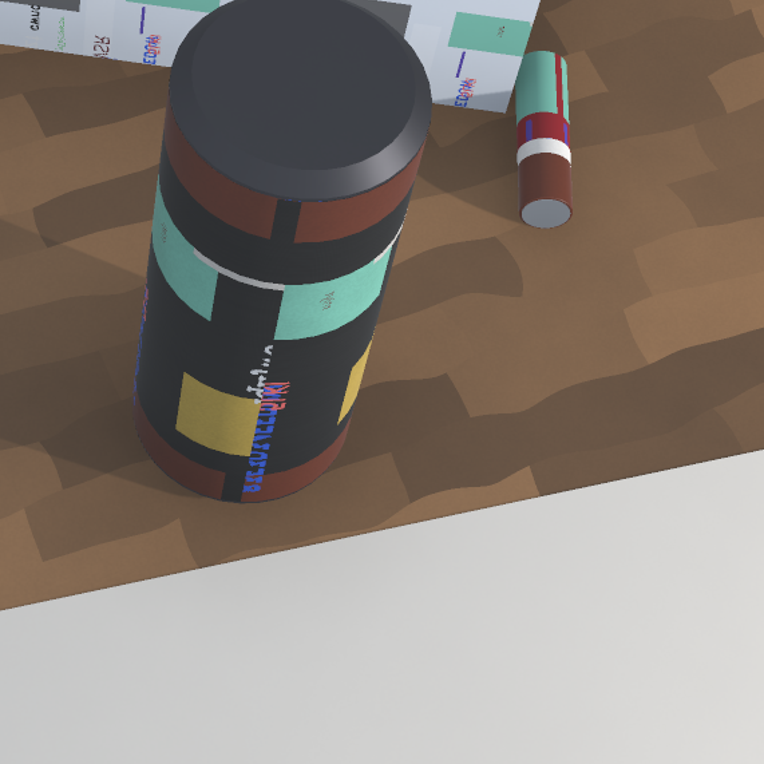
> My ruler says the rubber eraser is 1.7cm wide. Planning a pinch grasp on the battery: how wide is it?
The battery measures 1.4cm across.
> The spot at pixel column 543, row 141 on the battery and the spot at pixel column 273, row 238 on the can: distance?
The straight-line distance between the spot at pixel column 543, row 141 on the battery and the spot at pixel column 273, row 238 on the can is 16.8cm.
